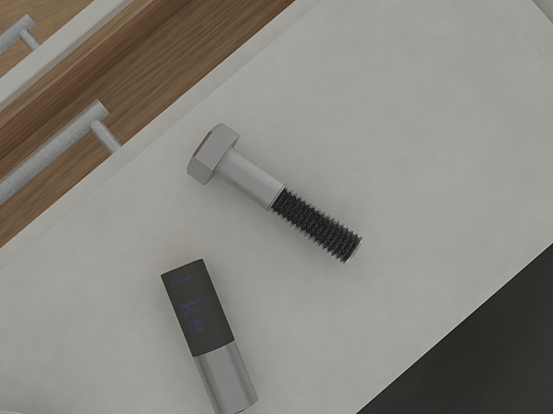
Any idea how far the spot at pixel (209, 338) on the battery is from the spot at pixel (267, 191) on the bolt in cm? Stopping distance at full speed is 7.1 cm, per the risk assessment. 7.1
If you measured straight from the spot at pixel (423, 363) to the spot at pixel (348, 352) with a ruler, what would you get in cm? 49.4
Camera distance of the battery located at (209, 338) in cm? 37.6
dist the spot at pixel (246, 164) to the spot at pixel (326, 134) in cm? 4.6
